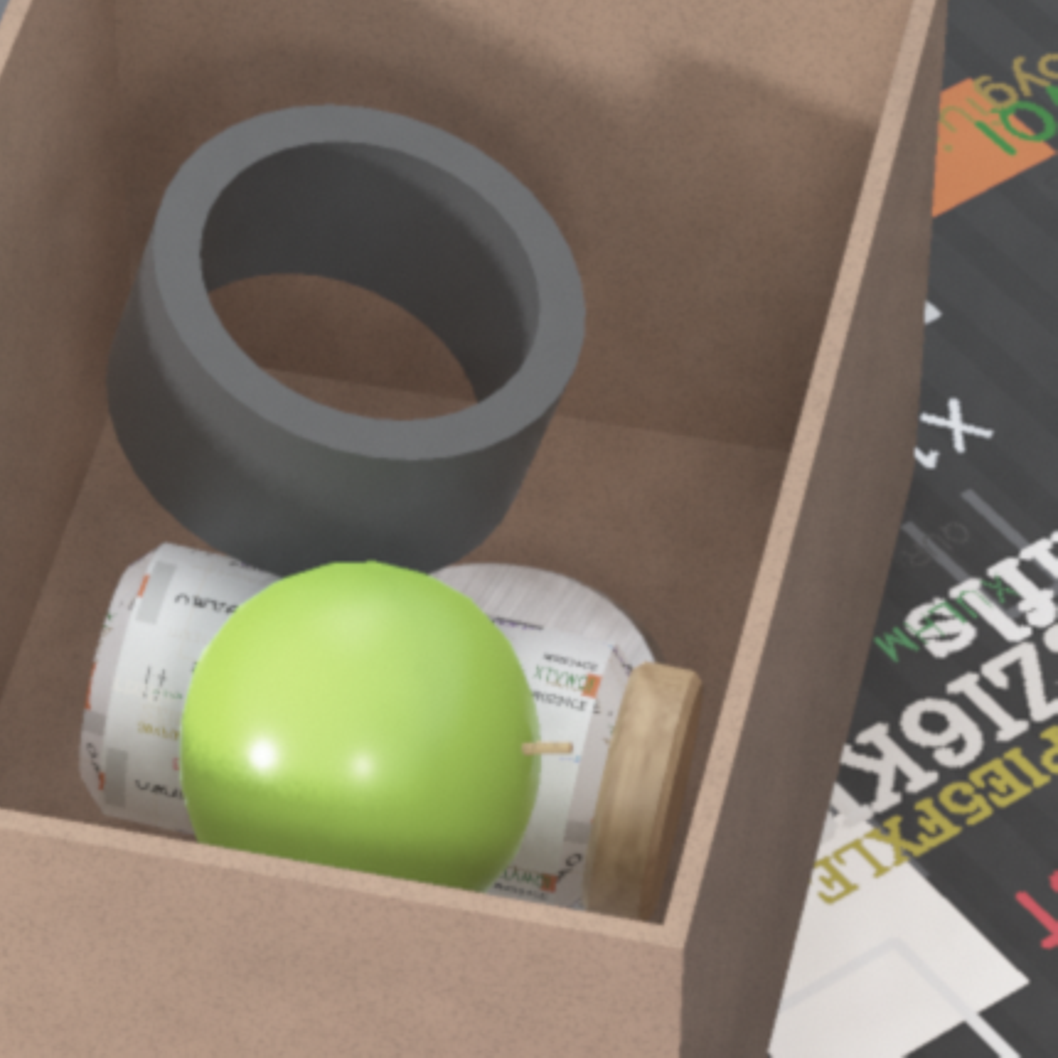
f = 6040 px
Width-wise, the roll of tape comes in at 0.09 meters.
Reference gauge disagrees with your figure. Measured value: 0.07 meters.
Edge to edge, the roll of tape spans 0.07 meters.
